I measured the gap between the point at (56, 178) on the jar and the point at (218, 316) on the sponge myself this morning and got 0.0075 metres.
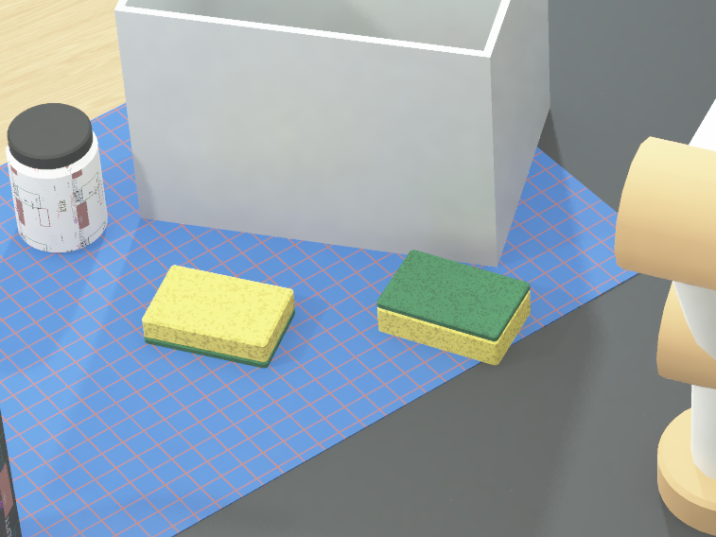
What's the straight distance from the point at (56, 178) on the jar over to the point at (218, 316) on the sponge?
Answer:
I think there's been a mix-up: it looks like 0.17 metres, not 0.0075 metres.
